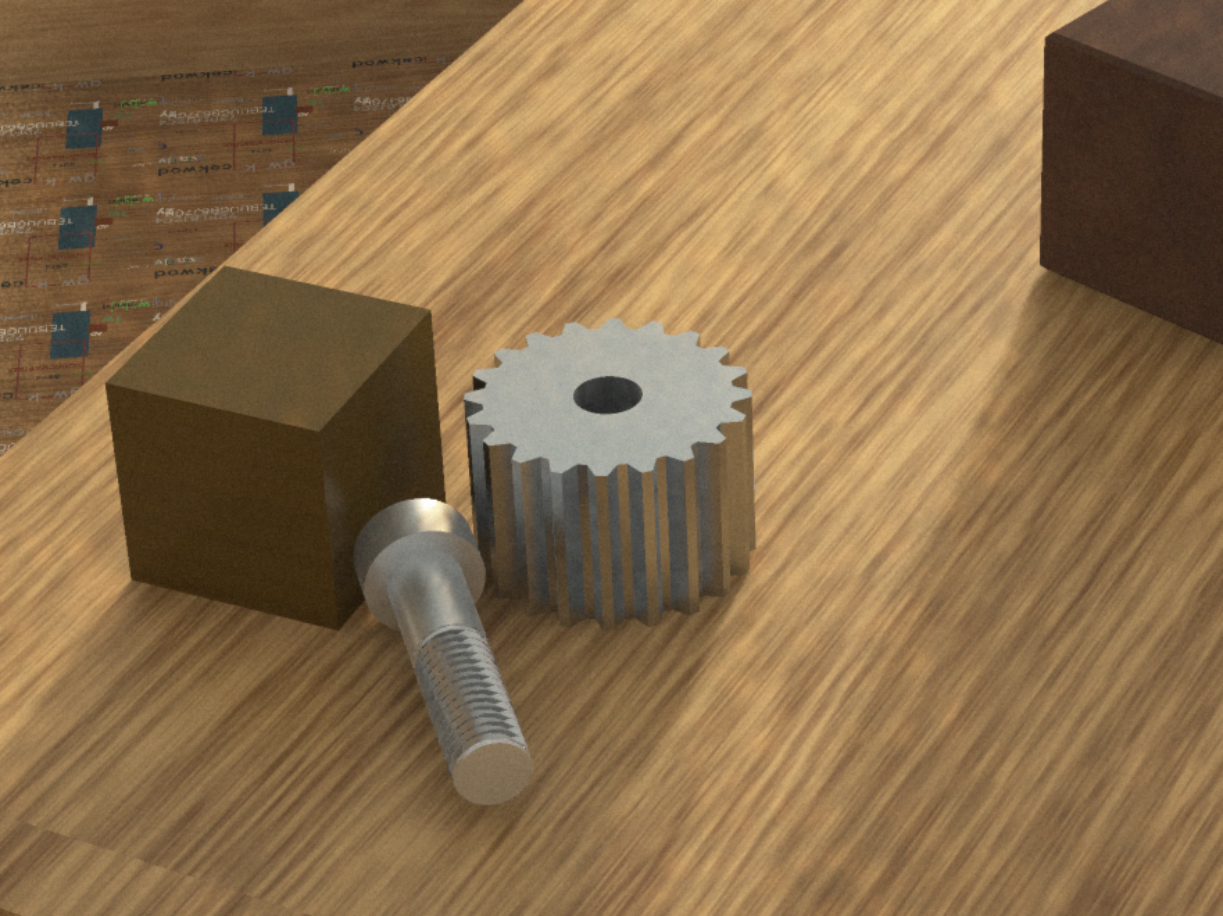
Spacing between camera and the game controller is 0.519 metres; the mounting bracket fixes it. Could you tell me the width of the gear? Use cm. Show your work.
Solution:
Distance ~ 50.9 cm
Opposite edges: (471, 484), (752, 464)
Span in the image = sqrt((752 - 471)**2 + (484 - 464)**2) = 282 px
Focal length ~ 4030 px
Actual span = distance * span in the image / focal length = 50.9 * 282 / 4030 = 3.6 cm
